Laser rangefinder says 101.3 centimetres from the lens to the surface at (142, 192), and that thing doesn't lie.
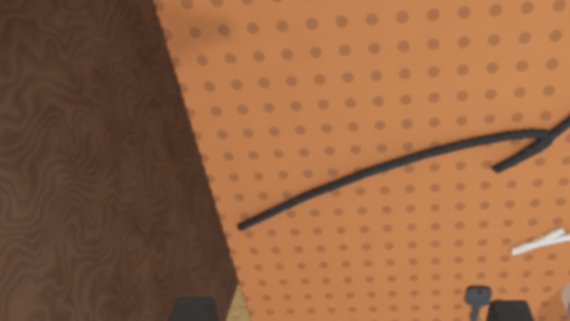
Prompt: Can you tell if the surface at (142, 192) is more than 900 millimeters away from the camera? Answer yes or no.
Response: Yes

